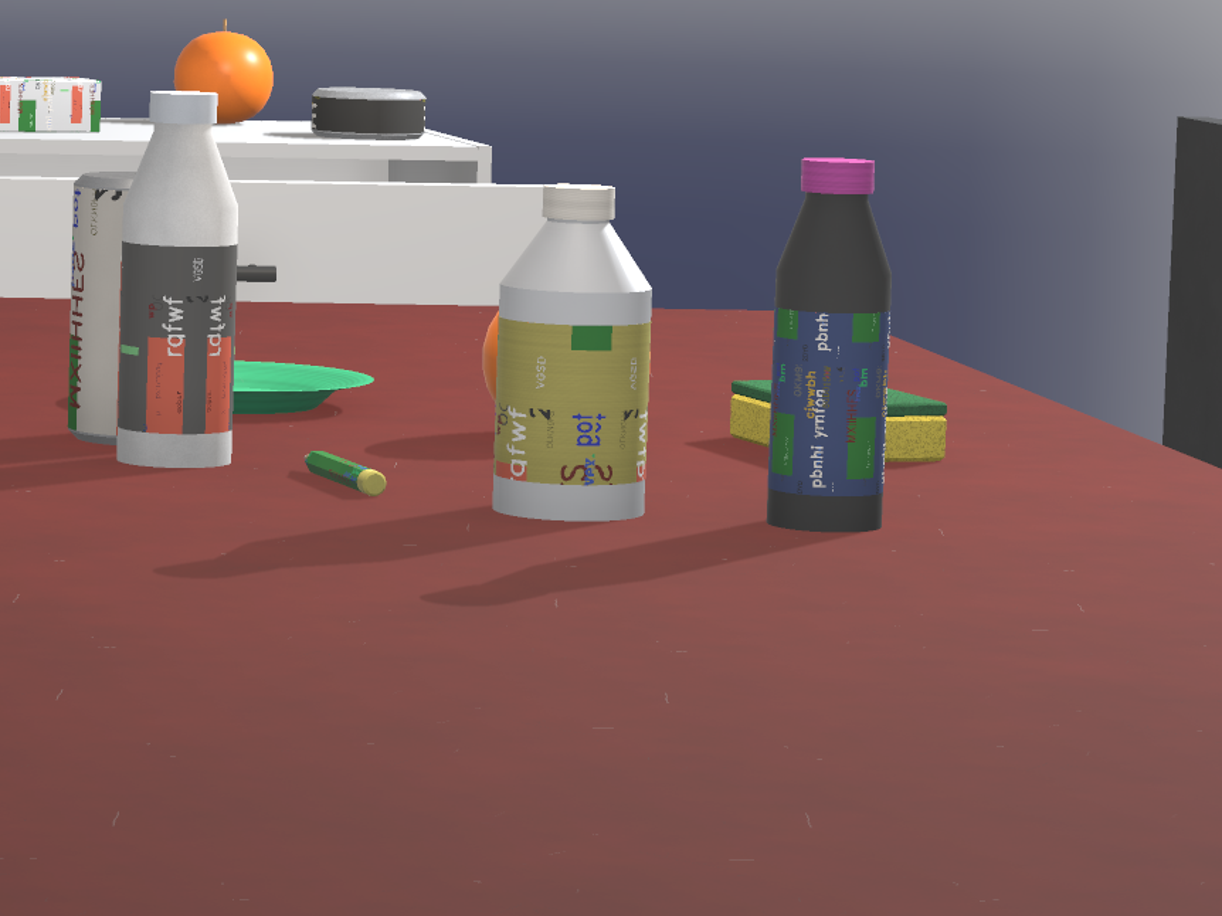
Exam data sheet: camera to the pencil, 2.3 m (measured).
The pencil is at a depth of 2.3 m.
